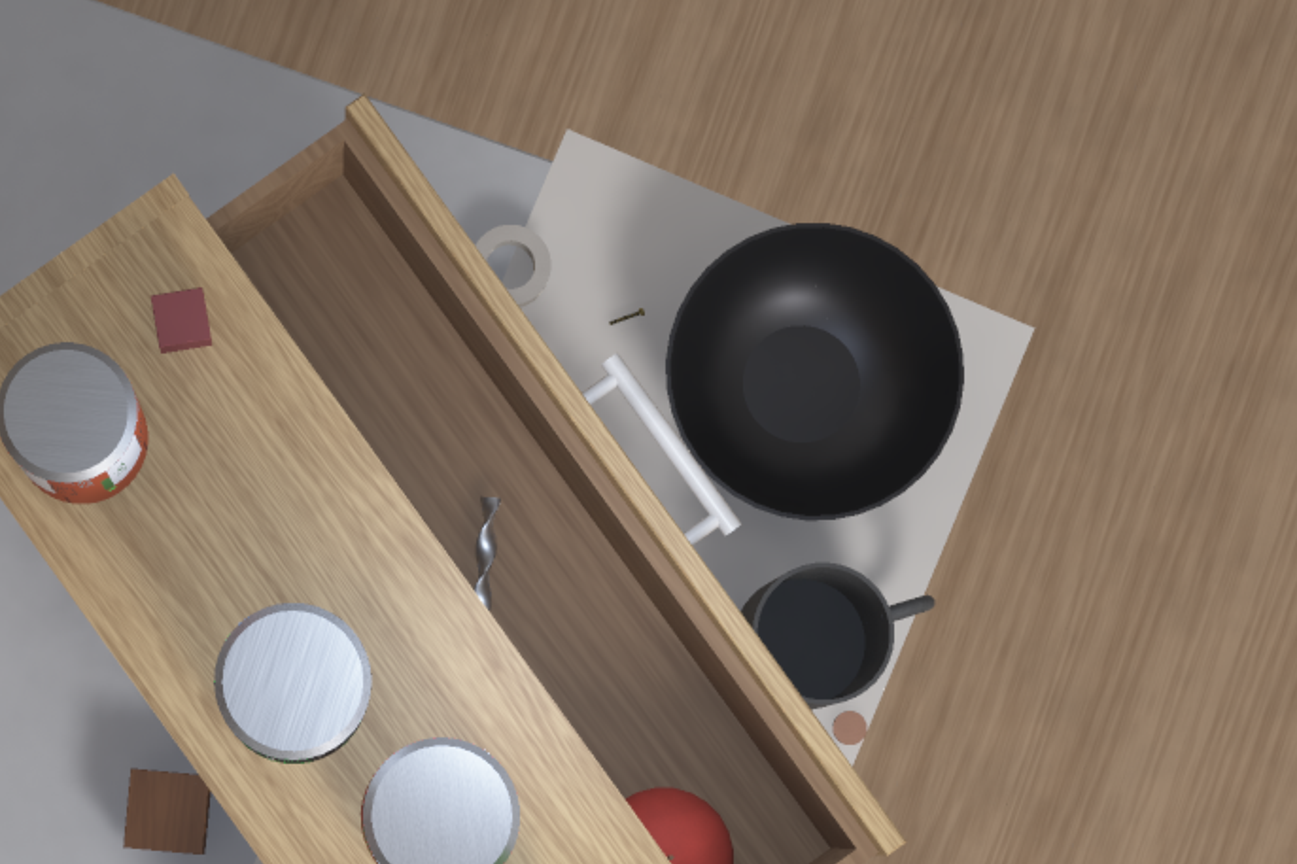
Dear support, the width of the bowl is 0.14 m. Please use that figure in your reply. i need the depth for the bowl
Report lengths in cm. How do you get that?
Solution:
Actual size ≈ 14.0 cm (from the question)
Edges: (666, 371), (963, 371)
Size in pixels = 963 - 666 = 297 px
Focal length ≈ 3730 px
Depth = focal length × actual size / size in pixels = 3730 × 14.0 / 297 = 175.8 cm
